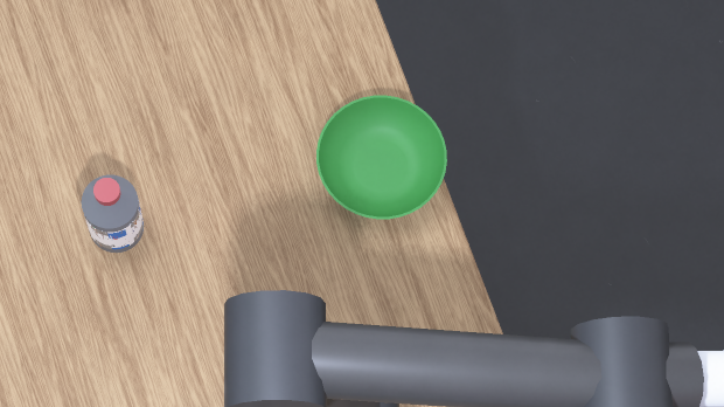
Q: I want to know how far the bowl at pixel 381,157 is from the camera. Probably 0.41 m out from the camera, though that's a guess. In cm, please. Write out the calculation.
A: Physical size ≈ 15.7 cm
Edge pixels: (317, 157), (446, 157)
Size in pixels = 446 - 317 = 129 px
Focal length ≈ 2020 px
Depth = focal length × physical size / size in pixels = 2020 × 15.7 / 129 = 245.8 cm
